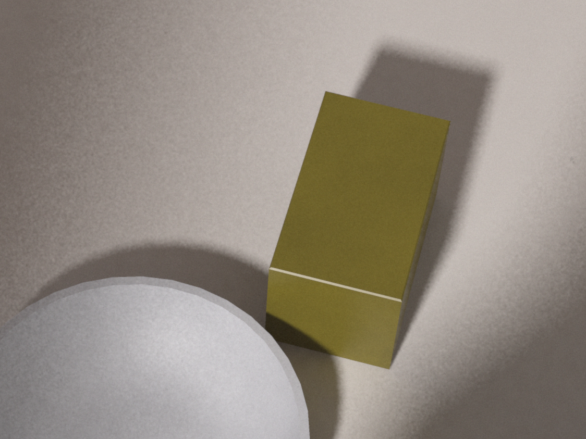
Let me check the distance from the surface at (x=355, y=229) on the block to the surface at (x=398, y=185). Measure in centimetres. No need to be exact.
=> Approx. 2 centimetres
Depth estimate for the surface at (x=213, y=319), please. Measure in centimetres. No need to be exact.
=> Approx. 63 centimetres
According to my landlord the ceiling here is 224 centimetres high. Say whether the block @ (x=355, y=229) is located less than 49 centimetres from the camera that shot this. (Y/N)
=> N
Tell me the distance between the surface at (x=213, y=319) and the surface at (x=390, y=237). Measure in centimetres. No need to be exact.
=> Approx. 6 centimetres
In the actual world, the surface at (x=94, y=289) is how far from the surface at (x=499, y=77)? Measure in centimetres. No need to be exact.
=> Approx. 18 centimetres
